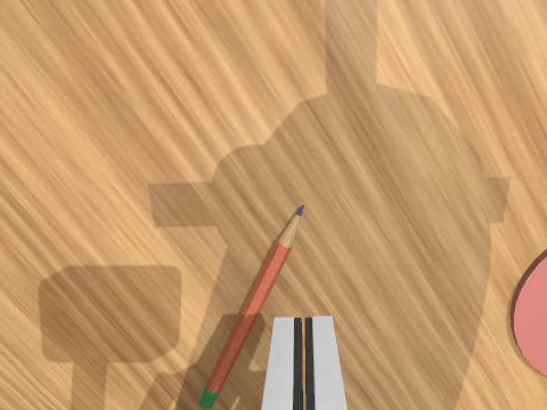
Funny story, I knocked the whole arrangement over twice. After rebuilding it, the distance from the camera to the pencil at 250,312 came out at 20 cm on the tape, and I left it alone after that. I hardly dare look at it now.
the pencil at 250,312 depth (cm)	20
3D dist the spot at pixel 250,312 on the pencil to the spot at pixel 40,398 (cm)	13.4
